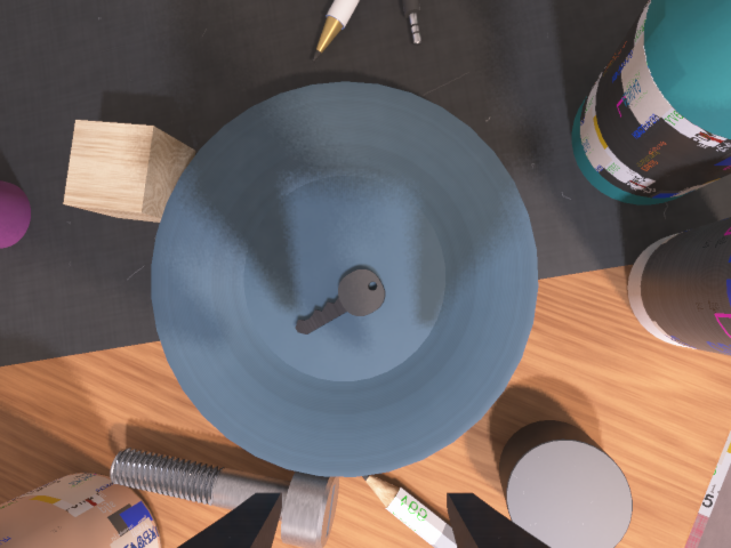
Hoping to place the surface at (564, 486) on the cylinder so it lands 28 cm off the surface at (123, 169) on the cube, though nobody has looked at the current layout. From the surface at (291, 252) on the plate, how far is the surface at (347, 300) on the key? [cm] 3.4 cm
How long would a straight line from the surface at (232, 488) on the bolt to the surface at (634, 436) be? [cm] 16.3 cm
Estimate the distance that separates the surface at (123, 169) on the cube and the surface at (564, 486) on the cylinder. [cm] 20.7 cm
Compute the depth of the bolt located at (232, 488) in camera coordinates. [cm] 21.4 cm
